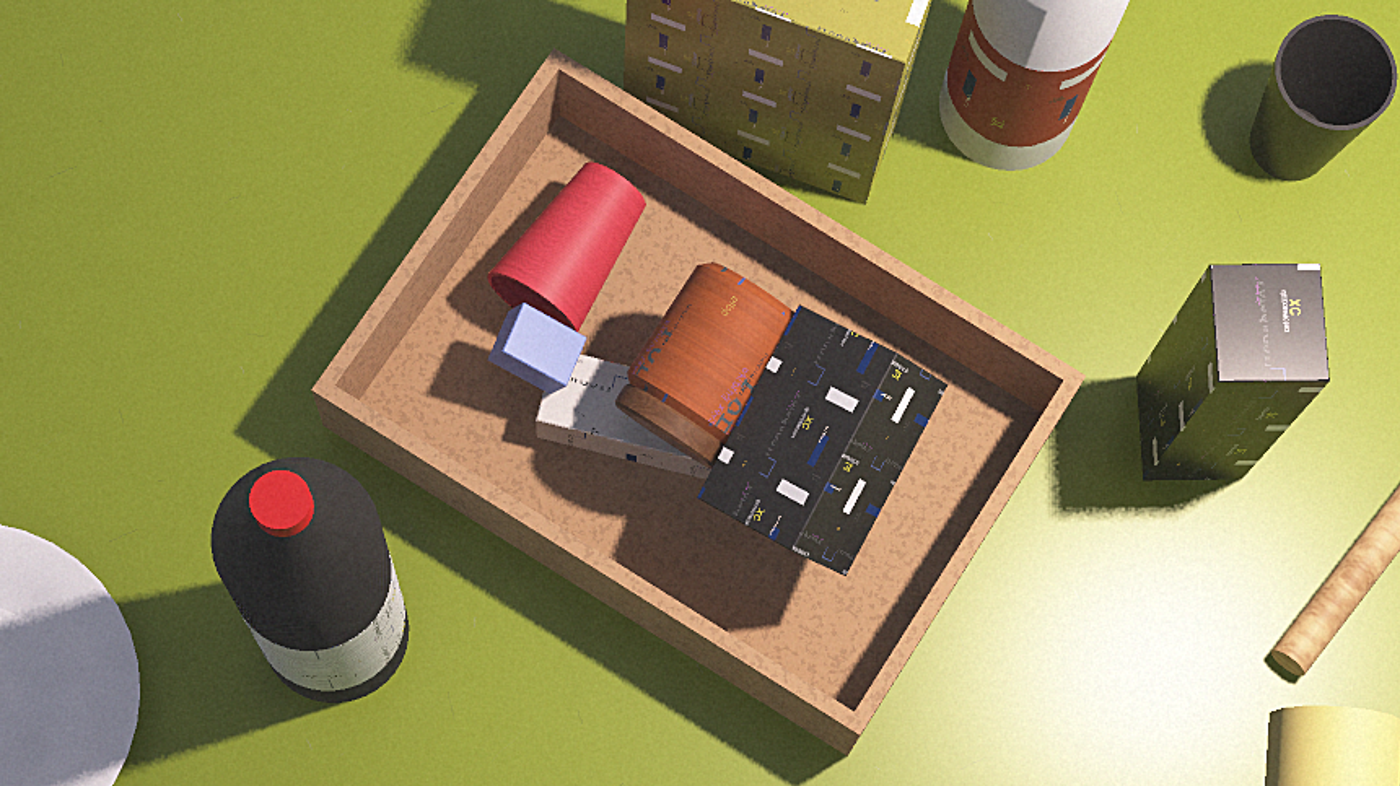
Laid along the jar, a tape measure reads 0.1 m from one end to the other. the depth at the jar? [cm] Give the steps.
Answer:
Physical size = 10.0 cm (given)
Opposite edges: (660, 437), (746, 279)
Apparent size = sqrt((746 - 660)**2 + (437 - 279)**2) = 180 px
Focal length ~ 2720 px
Depth = focal length * physical size / apparent size = 2720 * 10.0 / 180 = 151.1 cm
